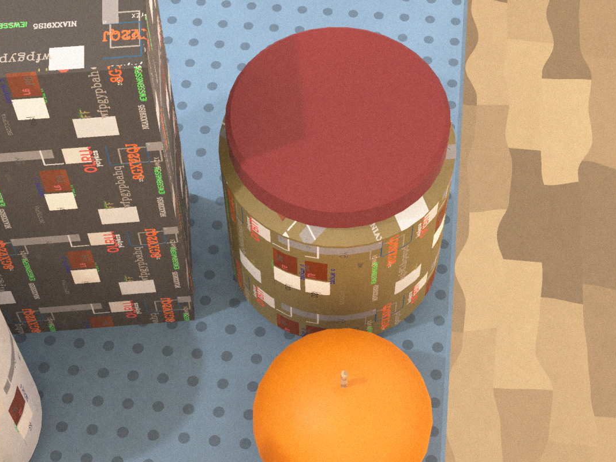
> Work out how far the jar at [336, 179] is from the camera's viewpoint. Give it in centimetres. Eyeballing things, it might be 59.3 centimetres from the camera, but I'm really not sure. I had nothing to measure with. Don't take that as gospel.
45.8
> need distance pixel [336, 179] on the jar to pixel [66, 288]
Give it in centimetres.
12.7
